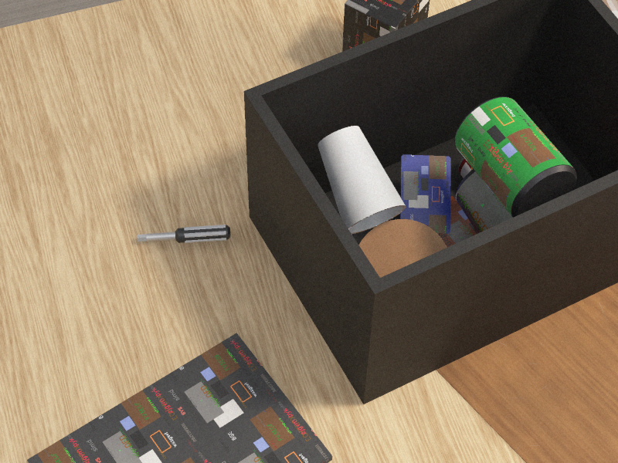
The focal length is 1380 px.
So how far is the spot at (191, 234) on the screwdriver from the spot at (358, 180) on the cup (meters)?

0.22 m

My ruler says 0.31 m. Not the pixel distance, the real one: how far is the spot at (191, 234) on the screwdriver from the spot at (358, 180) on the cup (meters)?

0.31 m

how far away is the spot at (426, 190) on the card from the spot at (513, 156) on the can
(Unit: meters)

0.28 m

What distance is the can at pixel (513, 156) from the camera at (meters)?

1.82 m

